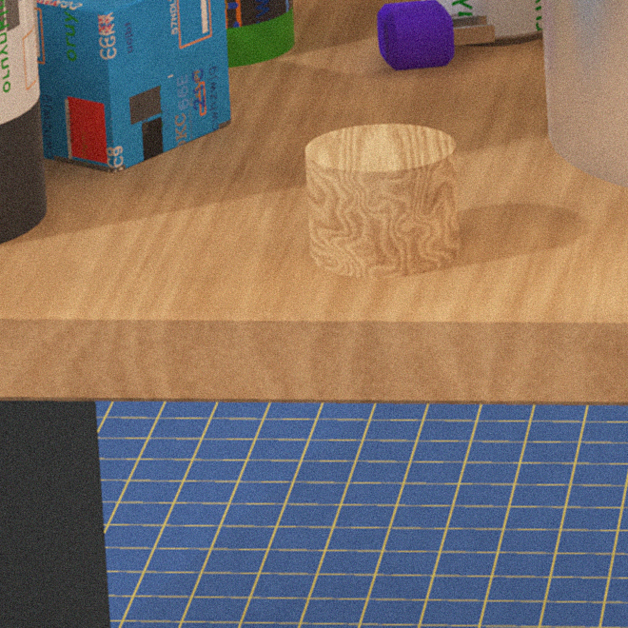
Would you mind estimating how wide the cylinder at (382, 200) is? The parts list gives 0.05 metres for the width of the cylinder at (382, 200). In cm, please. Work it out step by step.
Real size = 5.0 cm (from the question)
There's nothing to calculate: the width is 5.0 cm.
